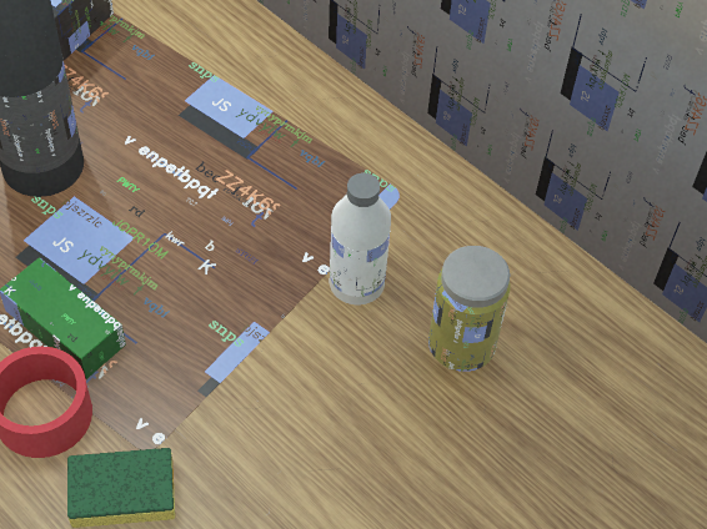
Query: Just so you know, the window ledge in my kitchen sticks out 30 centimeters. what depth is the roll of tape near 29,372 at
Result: Close to 125.1 centimeters.
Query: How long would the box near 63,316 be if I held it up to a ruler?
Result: My estimate is 12.4 centimeters.
